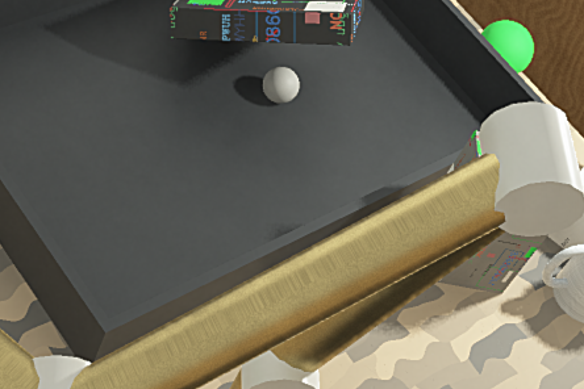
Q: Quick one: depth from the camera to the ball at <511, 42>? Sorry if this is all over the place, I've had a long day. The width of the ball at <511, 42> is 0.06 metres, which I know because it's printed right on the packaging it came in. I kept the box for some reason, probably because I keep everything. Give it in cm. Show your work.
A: True size ≈ 6.0 cm (from the question)
Opposite edges: (495, 22), (529, 59)
Size in pixels = √((529 - 495)² + (59 - 22)²) = 50 px
Focal length ≈ 1370 px
Distance = focal length × true size / size in pixels = 1370 × 6.0 / 50 = 164.4 cm
